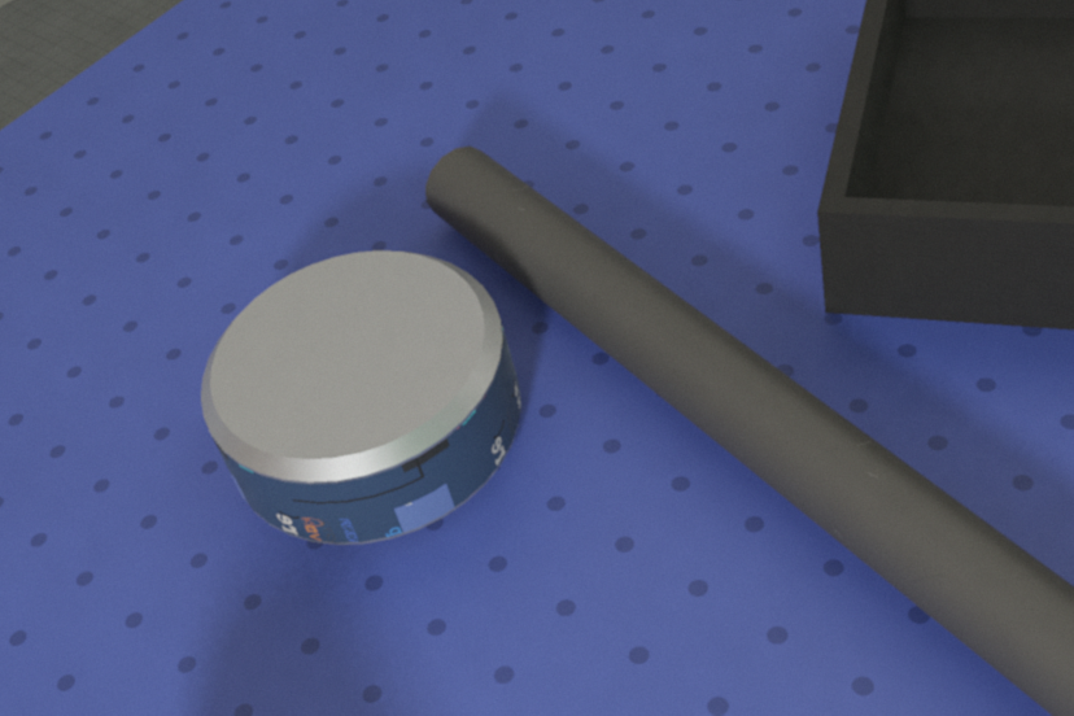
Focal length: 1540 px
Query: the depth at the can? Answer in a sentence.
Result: Seen from the camera, the can lies at a depth of 40.4 centimeters.
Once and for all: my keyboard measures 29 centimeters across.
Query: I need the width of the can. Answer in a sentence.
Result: The can measures 8.1 centimeters across.
